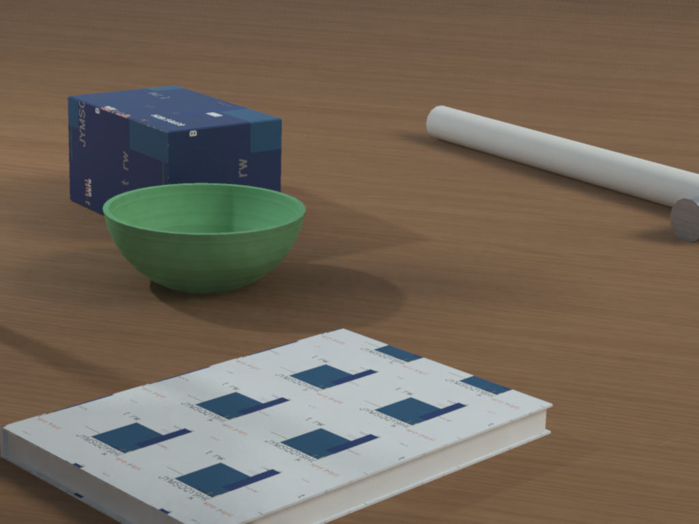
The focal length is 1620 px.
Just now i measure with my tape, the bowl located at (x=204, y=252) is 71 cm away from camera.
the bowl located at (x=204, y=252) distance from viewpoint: 71 cm
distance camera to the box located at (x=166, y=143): 79.9 cm
